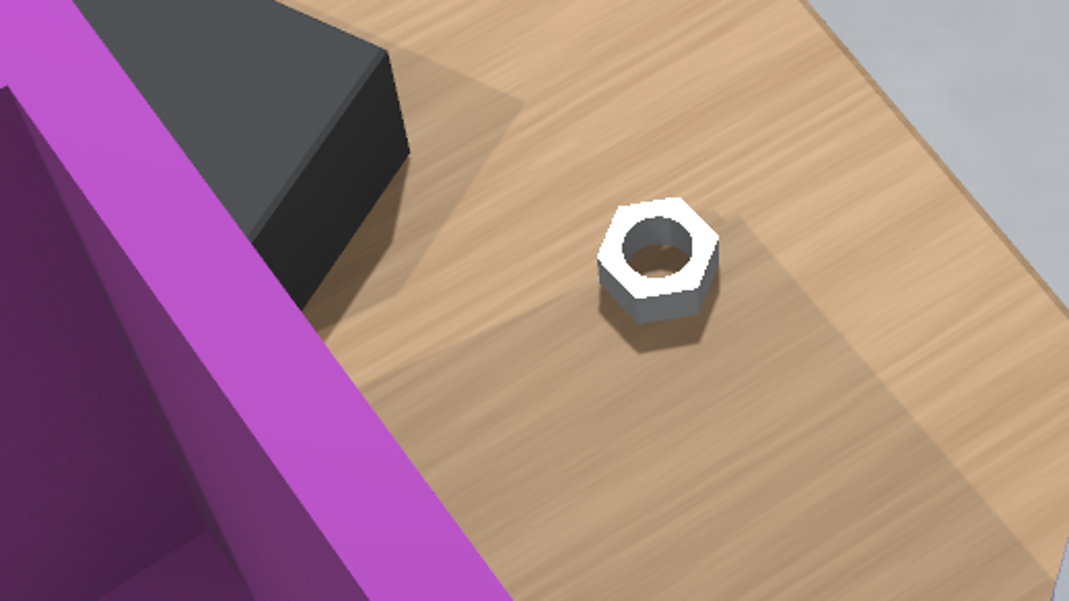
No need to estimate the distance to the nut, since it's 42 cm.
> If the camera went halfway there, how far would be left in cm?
21
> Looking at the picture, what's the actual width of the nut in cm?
1.9
